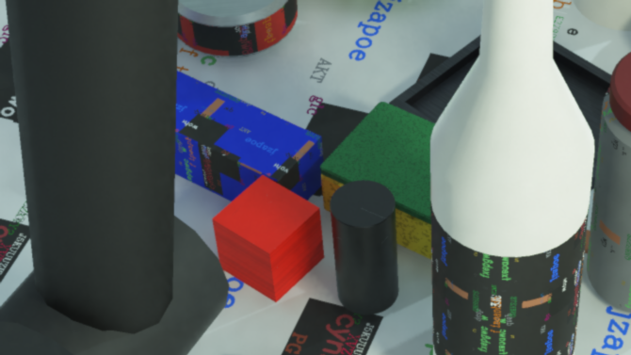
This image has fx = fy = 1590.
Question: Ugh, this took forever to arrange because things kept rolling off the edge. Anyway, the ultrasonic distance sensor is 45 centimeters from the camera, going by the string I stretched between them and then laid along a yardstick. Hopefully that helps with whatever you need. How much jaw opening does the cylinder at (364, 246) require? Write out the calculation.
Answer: Distance: about 87.4 cm
Edges: (333, 248), (395, 245)
Apparent size = sqrt((395 - 333)^2 + (248 - 245)^2) = 62 px
Physical size = distance * apparent size / focal length = 87.4 * 62 / 1590 = 3.4 cm
